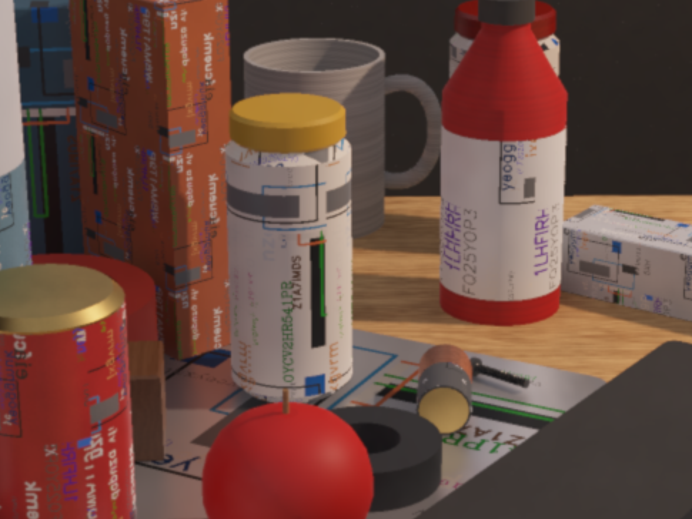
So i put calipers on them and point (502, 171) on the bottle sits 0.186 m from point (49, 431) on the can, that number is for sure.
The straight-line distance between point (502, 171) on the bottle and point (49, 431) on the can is 0.186 m.
